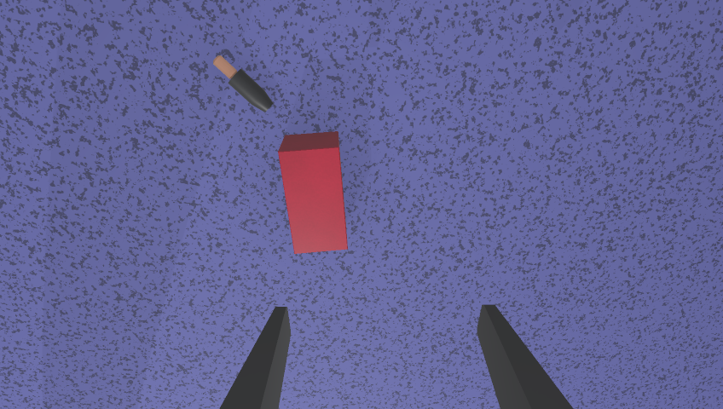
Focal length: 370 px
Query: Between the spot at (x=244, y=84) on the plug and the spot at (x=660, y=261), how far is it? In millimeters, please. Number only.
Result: 288
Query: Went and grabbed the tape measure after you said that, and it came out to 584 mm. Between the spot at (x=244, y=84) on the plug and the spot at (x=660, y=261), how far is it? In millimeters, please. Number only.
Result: 584
